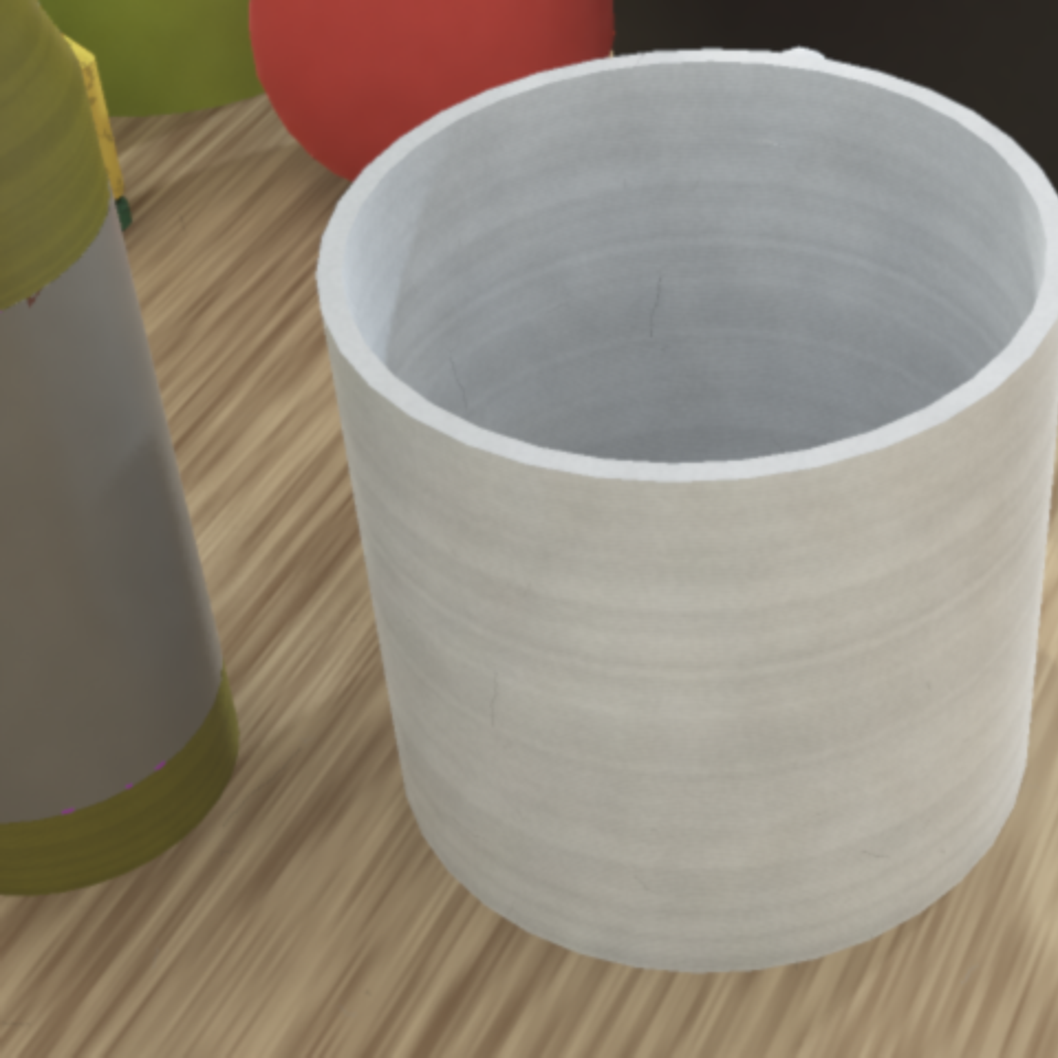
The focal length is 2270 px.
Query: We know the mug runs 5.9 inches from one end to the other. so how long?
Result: 5.9 inches
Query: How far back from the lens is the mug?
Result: 12.2 inches
